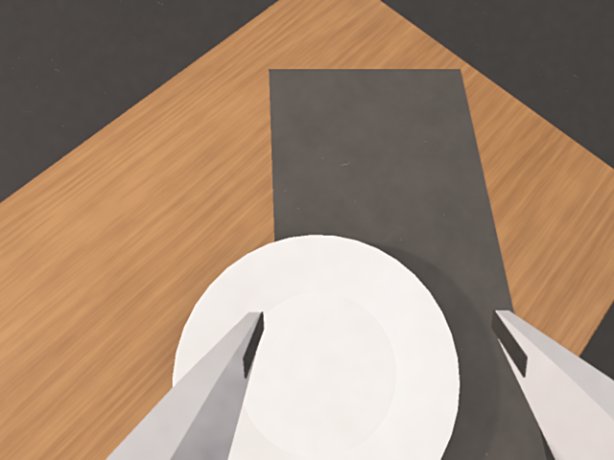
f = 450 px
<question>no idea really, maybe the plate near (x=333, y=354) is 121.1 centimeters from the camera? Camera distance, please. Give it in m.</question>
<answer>It's roughly 0.428 m from the lens.</answer>
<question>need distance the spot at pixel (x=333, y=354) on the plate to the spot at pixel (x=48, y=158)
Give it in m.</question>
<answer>approx 1.095 m</answer>
